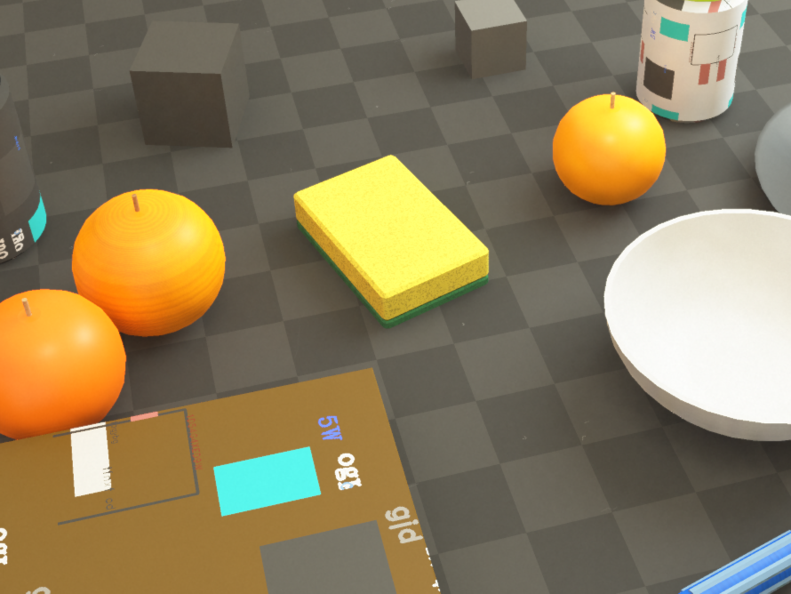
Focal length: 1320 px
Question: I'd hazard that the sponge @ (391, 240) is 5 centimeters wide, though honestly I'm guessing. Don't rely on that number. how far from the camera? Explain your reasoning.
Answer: Physical size ≈ 7.3 cm
Edge pixels: (342, 280), (437, 198)
Size in the image = sqrt((437 - 342)^2 + (280 - 198)^2) = 125 px
Distance from the camera = focal length * physical size / size in the image = 1320 * 7.3 / 125 = 77.1 cm
